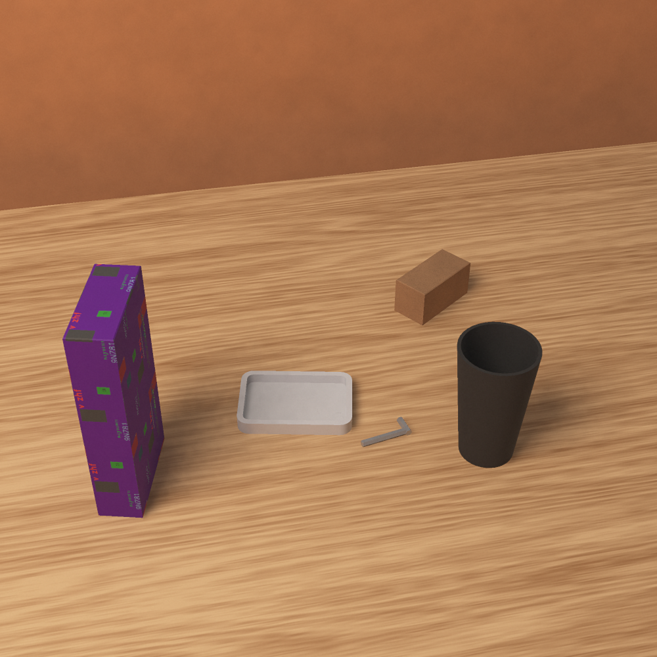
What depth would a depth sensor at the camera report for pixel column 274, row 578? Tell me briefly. It's 0.789 m away.
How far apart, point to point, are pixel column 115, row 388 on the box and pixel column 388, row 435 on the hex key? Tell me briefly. Looks like 0.263 m.
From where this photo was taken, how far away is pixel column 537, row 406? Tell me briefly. It's roughly 0.941 m from the lens.
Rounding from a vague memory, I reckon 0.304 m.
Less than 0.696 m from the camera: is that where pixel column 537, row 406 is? No.
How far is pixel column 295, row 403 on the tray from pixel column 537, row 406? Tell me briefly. Just about 0.22 m.
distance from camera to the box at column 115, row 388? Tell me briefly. It's roughly 0.747 m from the lens.
